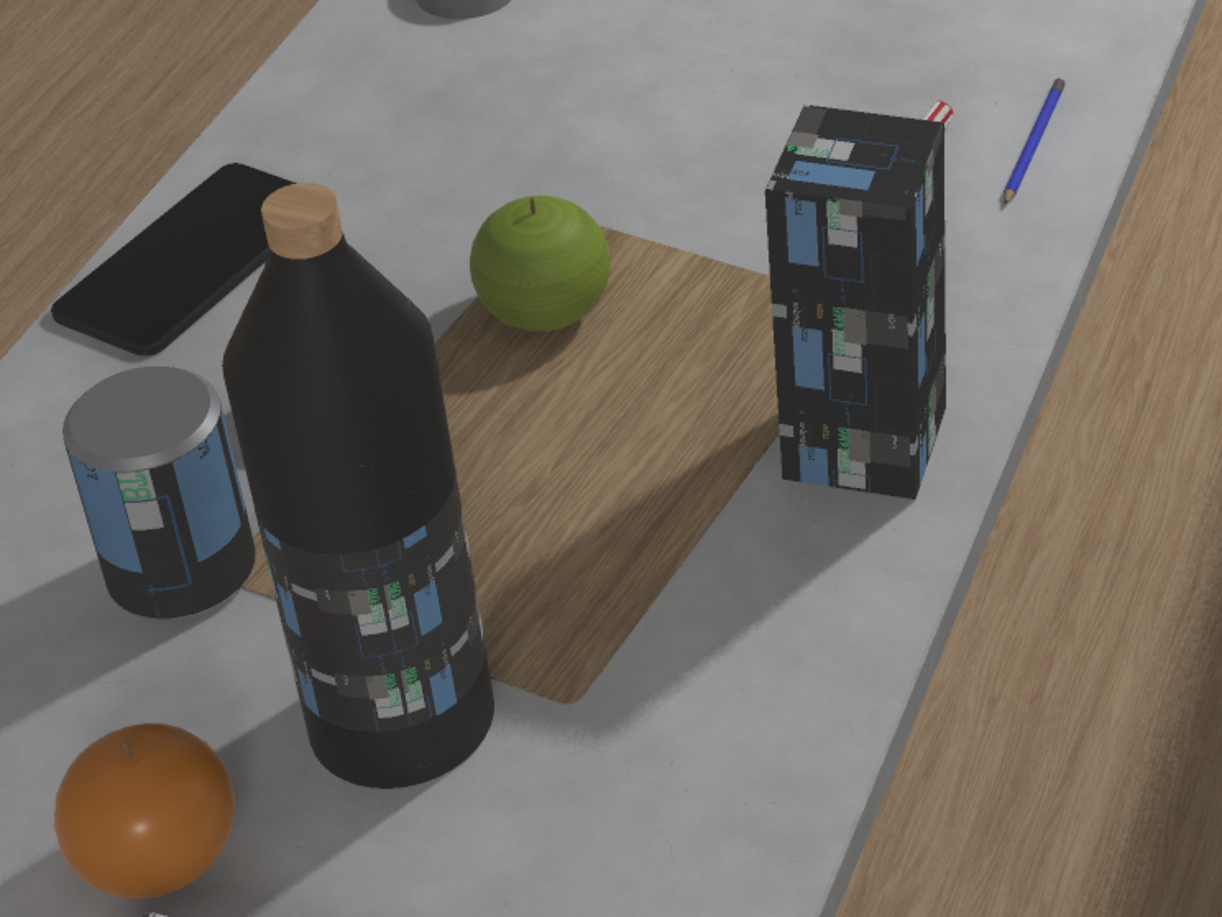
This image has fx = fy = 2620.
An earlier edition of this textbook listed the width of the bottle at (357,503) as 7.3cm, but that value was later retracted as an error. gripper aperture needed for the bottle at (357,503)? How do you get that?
Distance from the camera ≈ 113.1 cm
Edge pixels: (256, 504), (454, 464)
Span in pixels = sqrt((454 - 256)^2 + (504 - 464)^2) = 202 px
Real span = distance from the camera * span in pixels / focal length = 113.1 * 202 / 2620 = 8.7 cm
